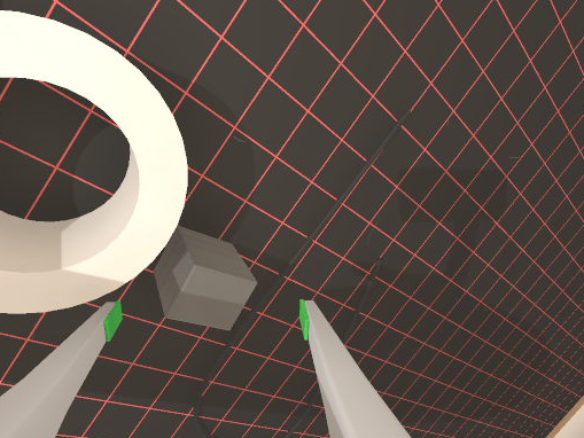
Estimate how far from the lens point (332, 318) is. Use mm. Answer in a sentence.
The z-distance from the camera to point (332, 318) is 311 mm.

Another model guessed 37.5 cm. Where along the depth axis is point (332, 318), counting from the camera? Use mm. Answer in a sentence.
Point (332, 318) has a depth from the camera of 311 mm.

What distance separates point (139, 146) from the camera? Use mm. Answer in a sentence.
The camera sees point (139, 146) at a depth of 136 mm.

